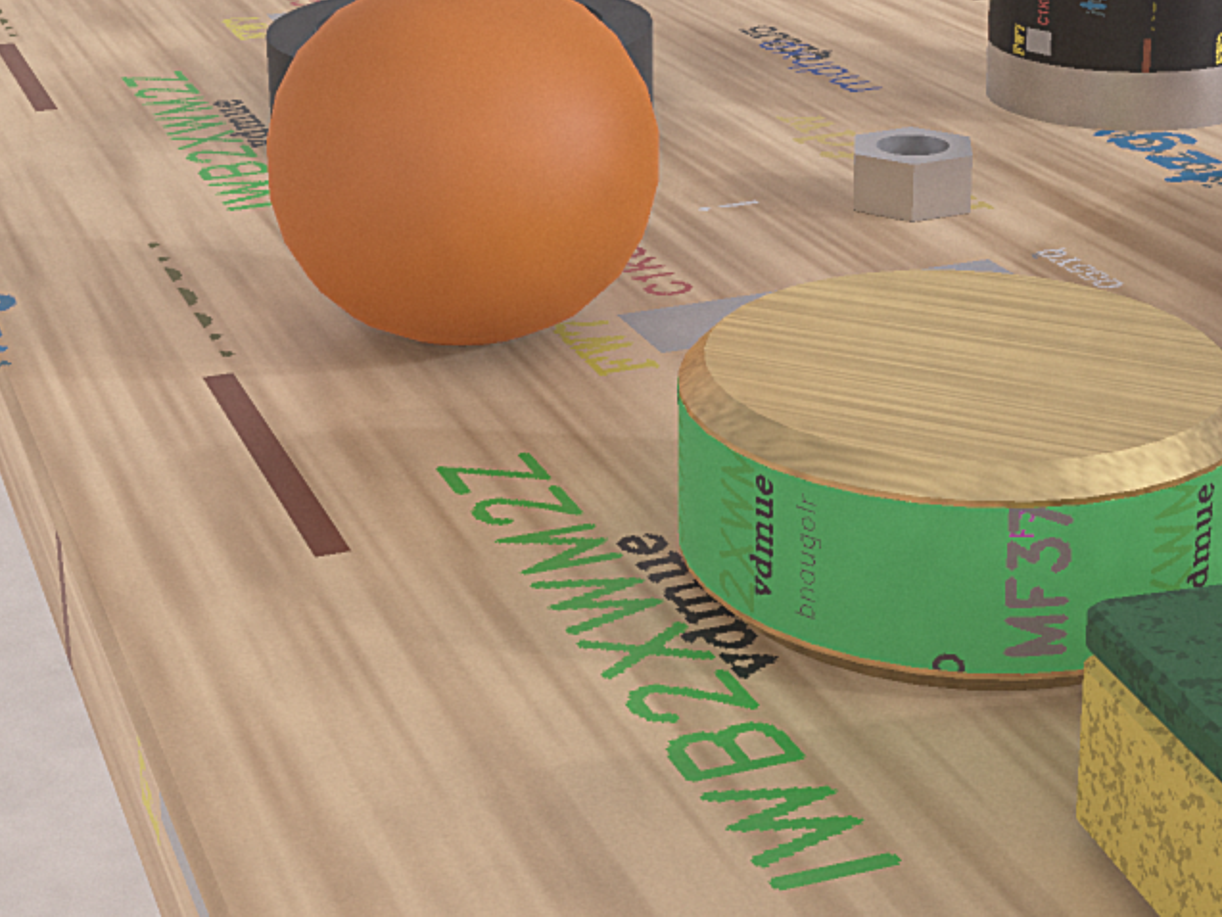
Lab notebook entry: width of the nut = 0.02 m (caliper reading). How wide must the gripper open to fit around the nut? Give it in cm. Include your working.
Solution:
True span ≈ 2.0 cm (given)
There's nothing to calculate: the width is 2.0 cm.
